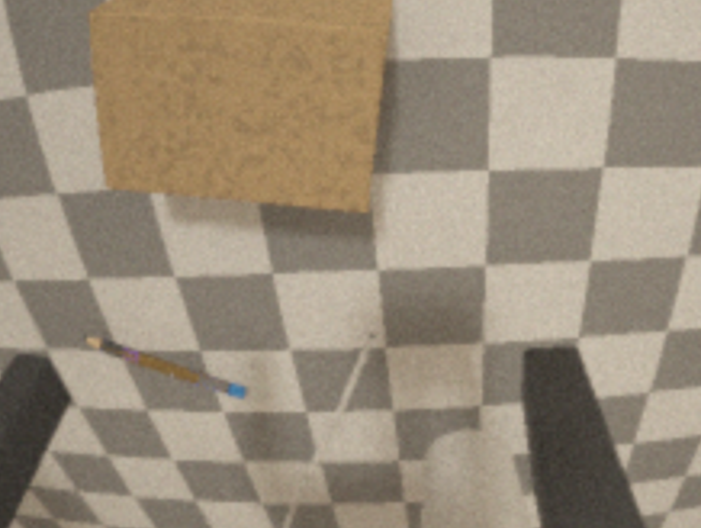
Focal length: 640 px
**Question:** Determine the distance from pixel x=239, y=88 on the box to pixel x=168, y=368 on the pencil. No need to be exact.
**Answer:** About 8 inches

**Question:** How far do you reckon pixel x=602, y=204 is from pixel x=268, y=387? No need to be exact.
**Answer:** About 8 inches

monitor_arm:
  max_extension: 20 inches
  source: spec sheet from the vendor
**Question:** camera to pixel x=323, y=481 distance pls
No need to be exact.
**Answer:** About 16 inches

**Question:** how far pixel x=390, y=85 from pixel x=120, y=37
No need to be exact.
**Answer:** About 4 inches

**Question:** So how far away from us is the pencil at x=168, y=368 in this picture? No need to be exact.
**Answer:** About 14 inches

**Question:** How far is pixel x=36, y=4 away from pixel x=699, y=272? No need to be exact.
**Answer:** About 13 inches

